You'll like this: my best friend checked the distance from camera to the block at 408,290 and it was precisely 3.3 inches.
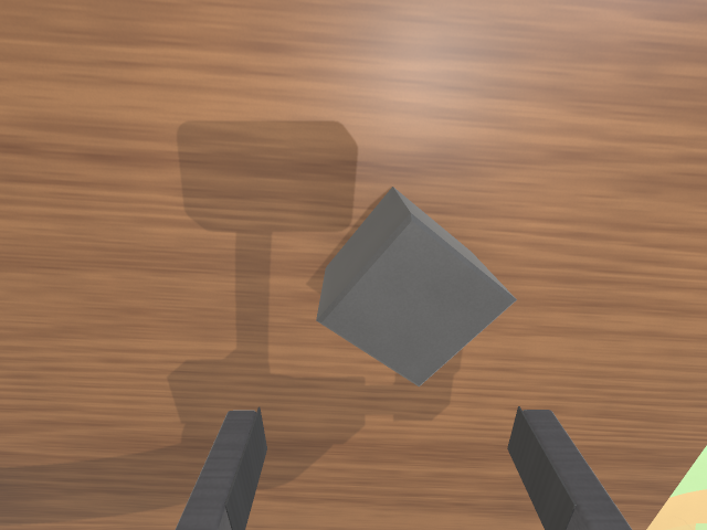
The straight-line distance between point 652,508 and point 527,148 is 8.8 inches.
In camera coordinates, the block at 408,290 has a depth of 3.3 inches.
